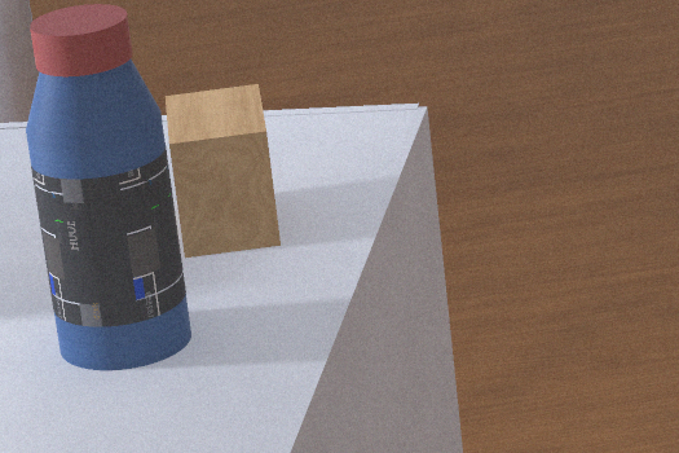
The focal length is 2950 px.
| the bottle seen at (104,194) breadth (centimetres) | 4.2 |
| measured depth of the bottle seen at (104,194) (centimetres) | 89.9 |
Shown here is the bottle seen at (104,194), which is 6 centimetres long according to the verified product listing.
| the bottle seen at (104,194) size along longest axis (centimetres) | 6 |
